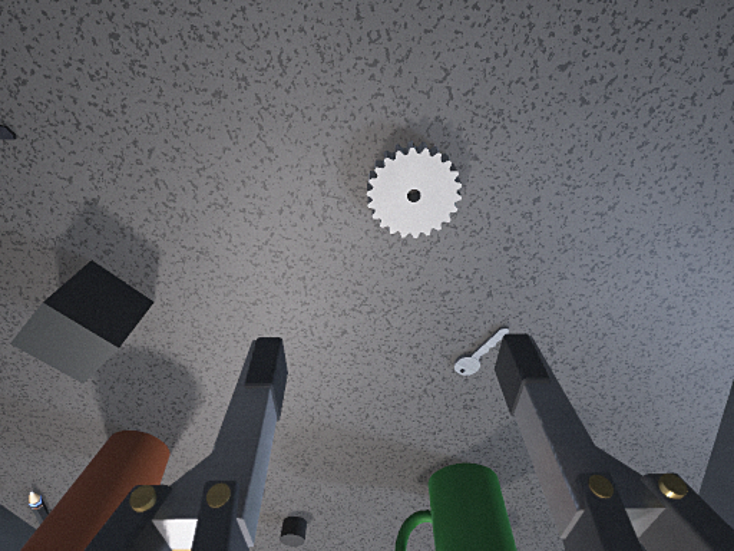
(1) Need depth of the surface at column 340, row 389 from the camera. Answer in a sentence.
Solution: It's about 31.5 cm away.
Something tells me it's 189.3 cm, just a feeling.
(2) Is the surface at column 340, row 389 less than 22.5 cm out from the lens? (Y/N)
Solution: N
